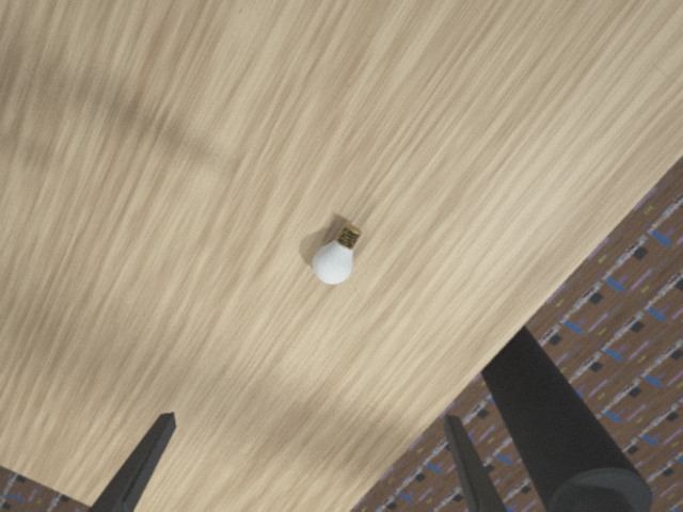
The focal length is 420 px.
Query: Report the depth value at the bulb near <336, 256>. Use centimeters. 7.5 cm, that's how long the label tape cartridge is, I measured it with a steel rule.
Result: 29 cm
